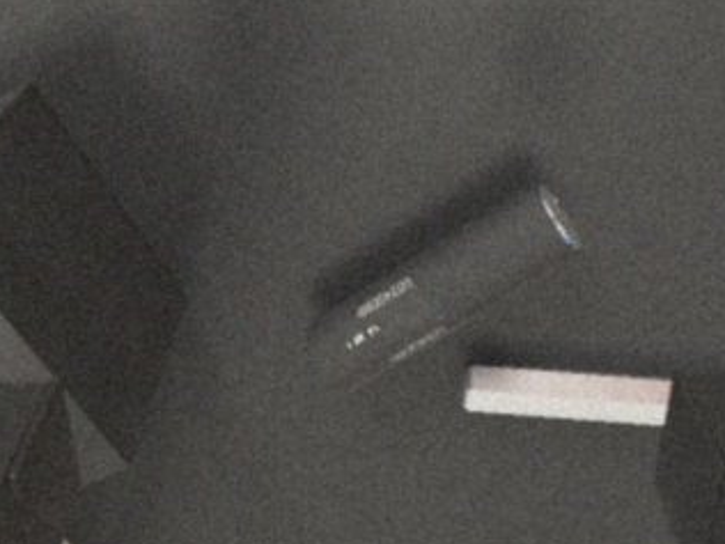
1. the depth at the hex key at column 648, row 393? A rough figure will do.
Estimated at 0.18 metres.
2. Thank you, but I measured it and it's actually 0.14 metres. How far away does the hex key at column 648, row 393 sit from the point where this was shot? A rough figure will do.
0.14 metres from the camera.
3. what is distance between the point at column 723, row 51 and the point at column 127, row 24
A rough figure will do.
0.08 metres
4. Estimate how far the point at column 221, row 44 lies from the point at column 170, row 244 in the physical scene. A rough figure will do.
Straight line: 0.03 metres.
